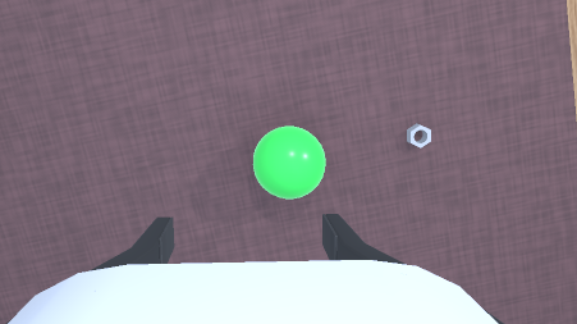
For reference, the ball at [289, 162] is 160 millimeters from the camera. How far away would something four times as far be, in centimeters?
That would be 64cm.
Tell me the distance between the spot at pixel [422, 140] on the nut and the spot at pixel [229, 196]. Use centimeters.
I get 9.3cm.
